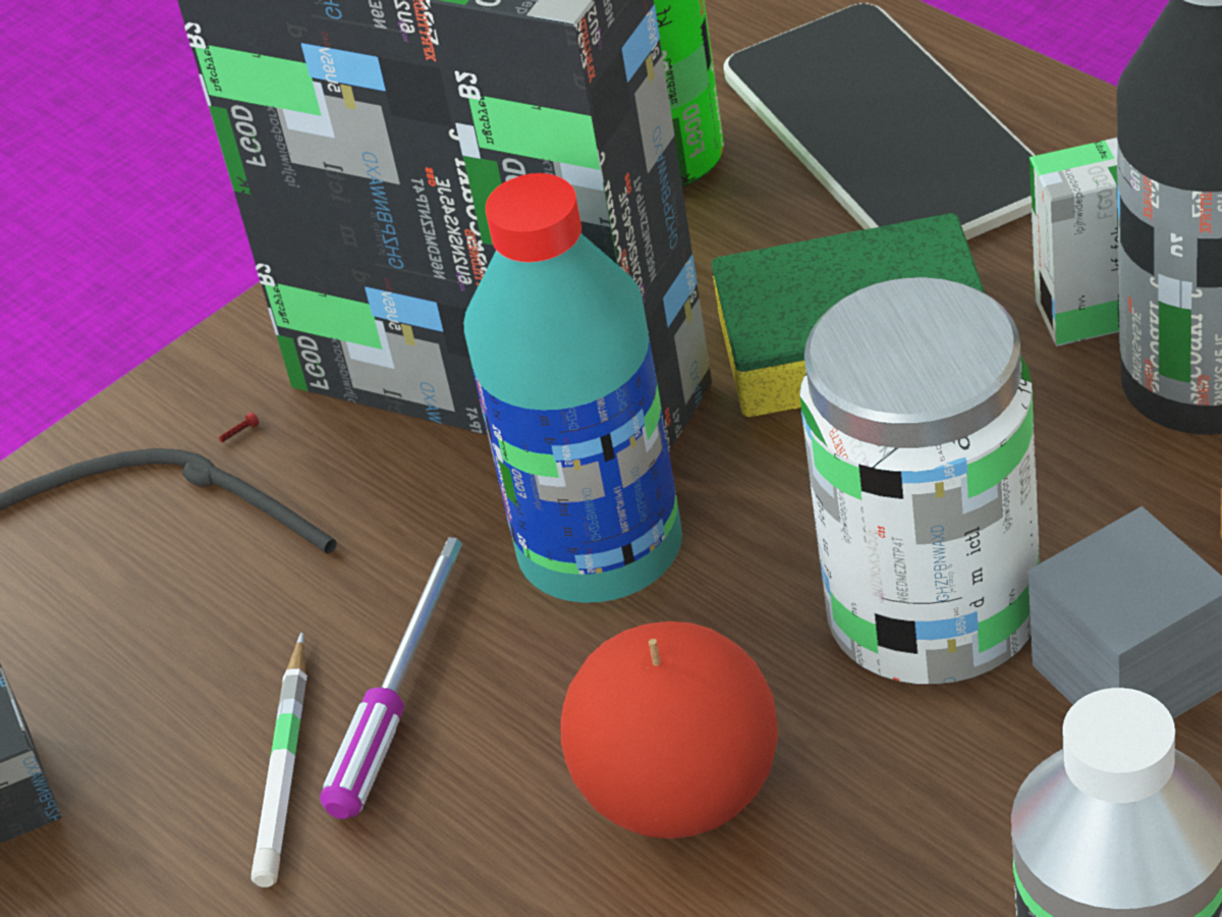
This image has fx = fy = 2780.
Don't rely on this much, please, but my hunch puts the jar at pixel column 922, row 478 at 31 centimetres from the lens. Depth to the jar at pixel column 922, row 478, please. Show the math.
True size ≈ 7.3 cm
Edges: (810, 486), (1035, 475)
Apparent size = √((1035 - 810)² + (486 - 475)²) = 225 px
Distance = focal length × true size / apparent size = 2780 × 7.3 / 225 = 90.2 cm
